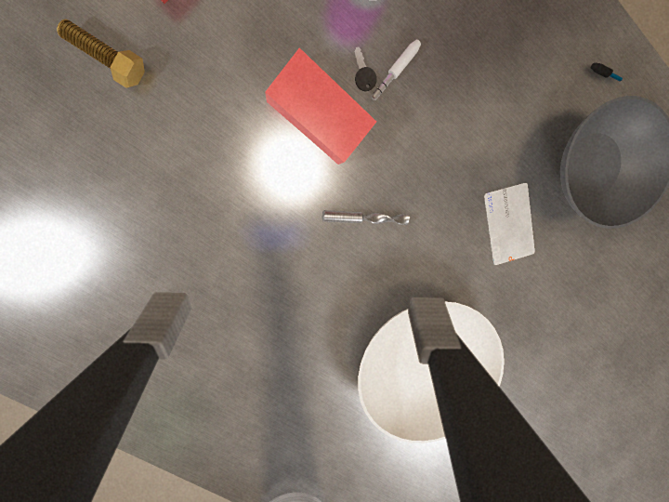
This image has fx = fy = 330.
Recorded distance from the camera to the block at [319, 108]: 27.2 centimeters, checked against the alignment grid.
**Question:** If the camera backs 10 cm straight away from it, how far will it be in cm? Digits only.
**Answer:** 37.2

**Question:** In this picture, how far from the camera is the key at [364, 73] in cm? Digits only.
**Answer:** 30

